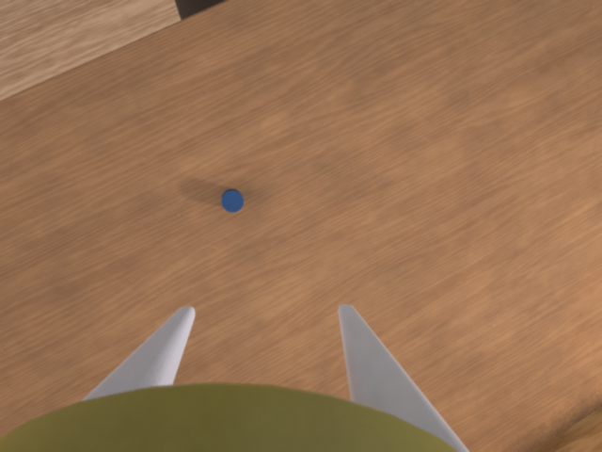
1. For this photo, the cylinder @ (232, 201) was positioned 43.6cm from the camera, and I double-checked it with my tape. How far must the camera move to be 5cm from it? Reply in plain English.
That comes to 38.6cm.
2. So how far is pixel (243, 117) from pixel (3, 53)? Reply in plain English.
141cm
